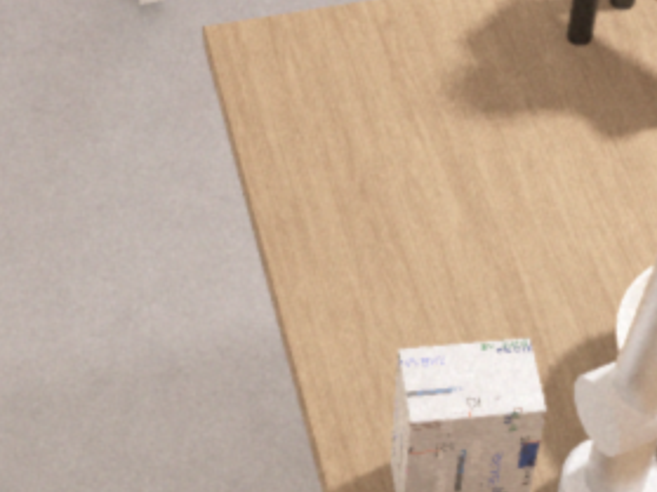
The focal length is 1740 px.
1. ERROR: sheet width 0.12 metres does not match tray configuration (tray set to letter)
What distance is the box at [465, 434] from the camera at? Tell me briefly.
In camera coordinates, the box at [465, 434] has a depth of 1.29 metres.
